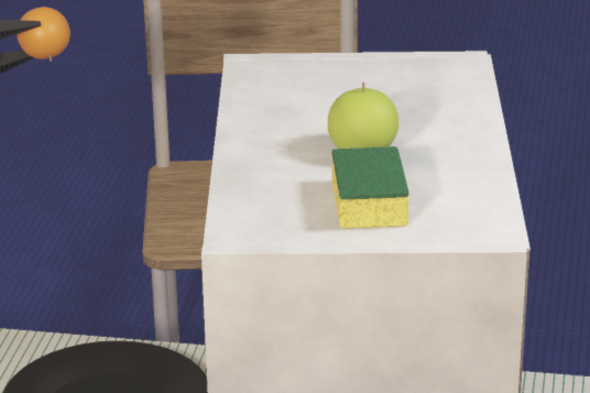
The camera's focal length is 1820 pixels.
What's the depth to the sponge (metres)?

1.71

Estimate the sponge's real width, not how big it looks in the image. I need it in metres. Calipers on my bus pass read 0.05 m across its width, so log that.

0.07

